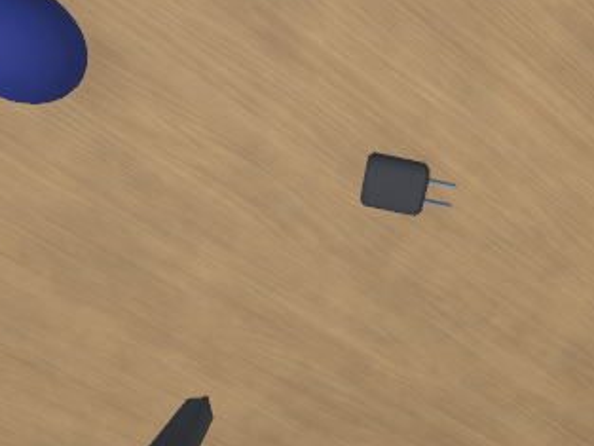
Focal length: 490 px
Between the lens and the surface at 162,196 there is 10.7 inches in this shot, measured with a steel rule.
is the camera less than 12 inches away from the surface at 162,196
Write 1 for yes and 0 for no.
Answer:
1
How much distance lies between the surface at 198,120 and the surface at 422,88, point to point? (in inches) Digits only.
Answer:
4.2
